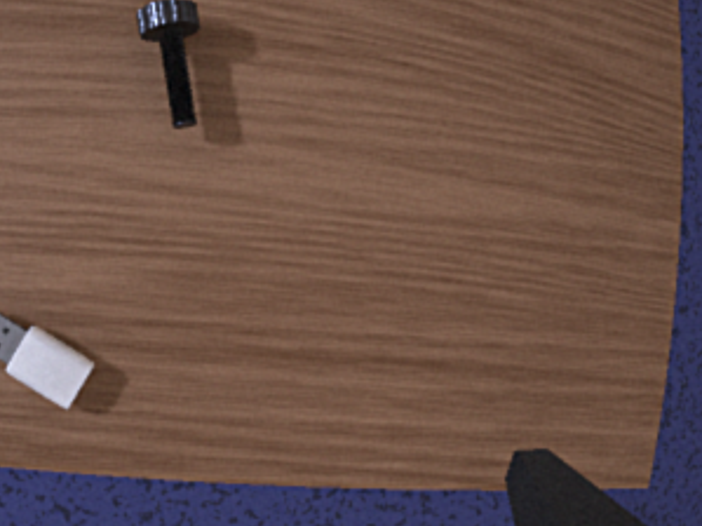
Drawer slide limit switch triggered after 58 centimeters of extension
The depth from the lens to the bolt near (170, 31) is 20 centimeters.
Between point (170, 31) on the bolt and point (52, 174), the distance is 6 centimeters.
